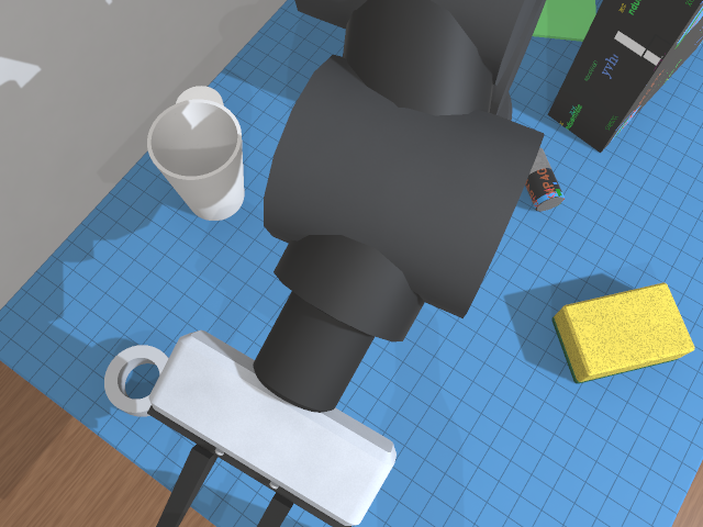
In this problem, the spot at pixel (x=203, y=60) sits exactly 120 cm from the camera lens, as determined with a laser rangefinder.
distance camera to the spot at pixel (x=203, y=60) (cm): 120
